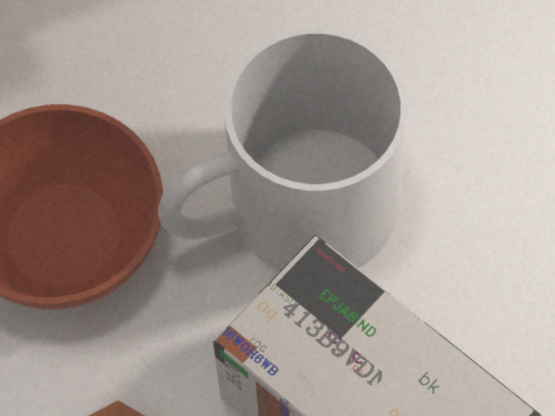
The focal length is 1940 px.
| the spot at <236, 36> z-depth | 0.95 meters |
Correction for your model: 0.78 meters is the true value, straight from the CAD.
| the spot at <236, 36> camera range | 0.78 meters |
